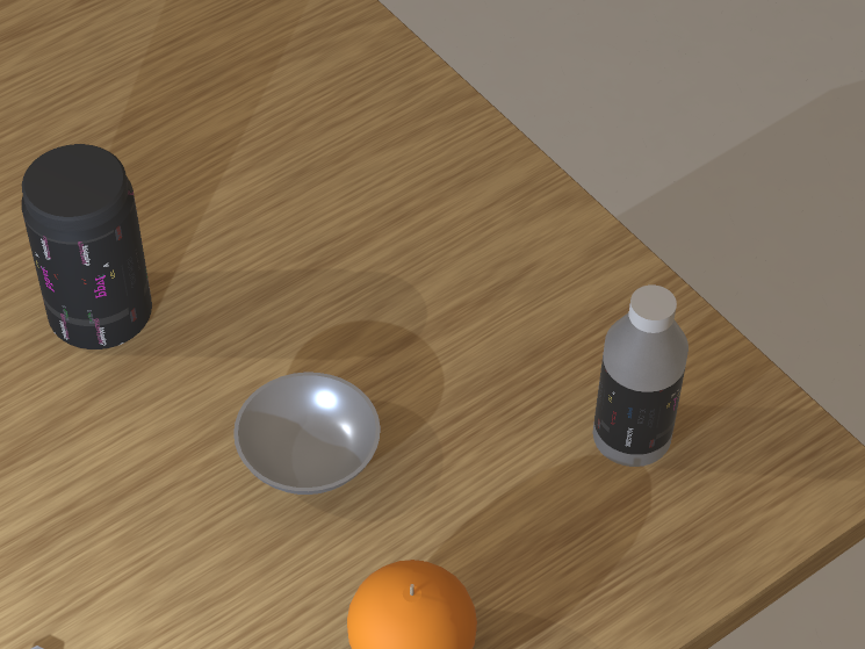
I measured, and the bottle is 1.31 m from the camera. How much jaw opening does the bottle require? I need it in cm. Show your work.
Distance from the camera = 131.0 cm (from the question)
Endpoints: (602, 370), (682, 381)
Span in pixels = sqrt((682 - 602)^2 + (381 - 370)^2) = 81 px
Focal length ≈ 1940 px
Real span = distance from the camera * span in pixels / focal length = 131.0 * 81 / 1940 = 5.5 cm
